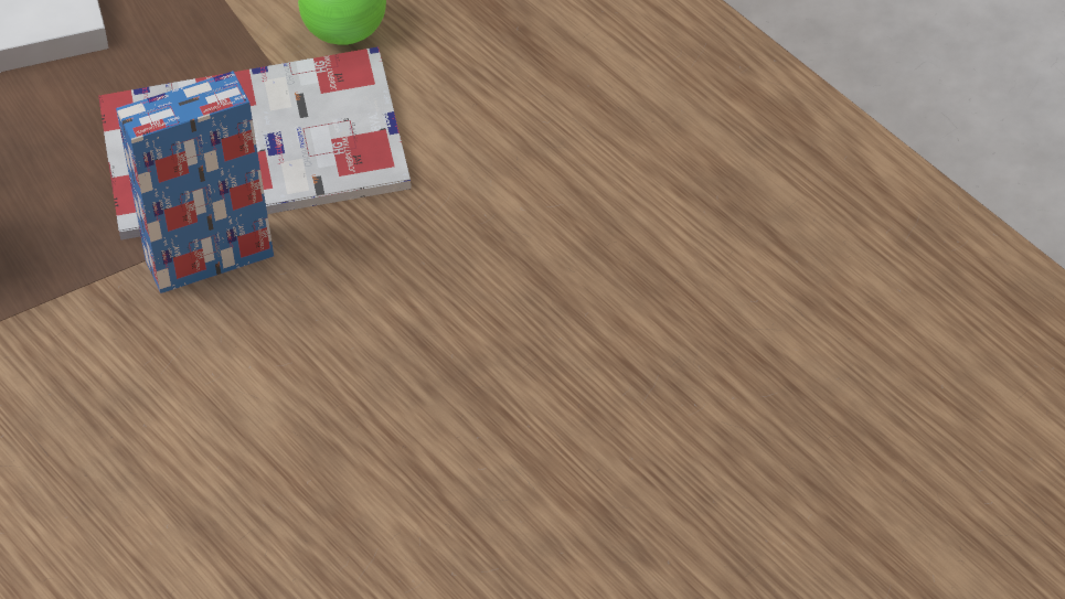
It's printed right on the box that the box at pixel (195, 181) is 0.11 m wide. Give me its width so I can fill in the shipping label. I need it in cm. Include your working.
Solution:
Physical size ≈ 11.0 cm (as stated)
Answer: 11.0 cm
